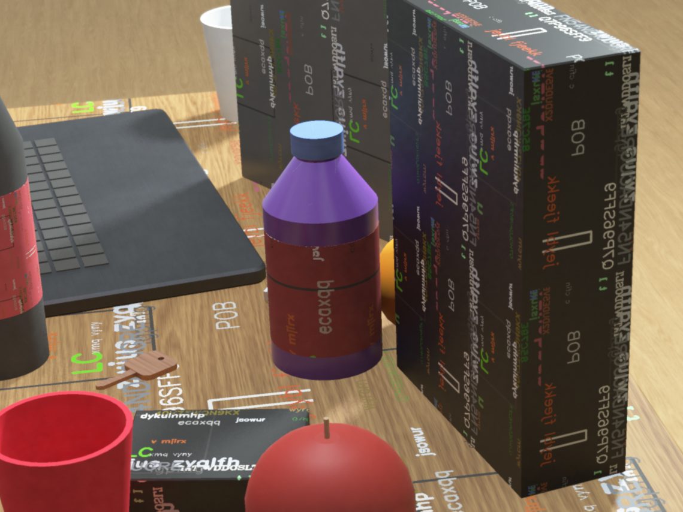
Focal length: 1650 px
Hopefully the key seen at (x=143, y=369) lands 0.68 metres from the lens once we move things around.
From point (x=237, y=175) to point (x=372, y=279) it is 0.34 metres.
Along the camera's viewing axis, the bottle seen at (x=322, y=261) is 0.93 metres out.
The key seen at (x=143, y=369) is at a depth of 0.98 metres.
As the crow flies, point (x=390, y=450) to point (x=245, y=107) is 0.52 metres.
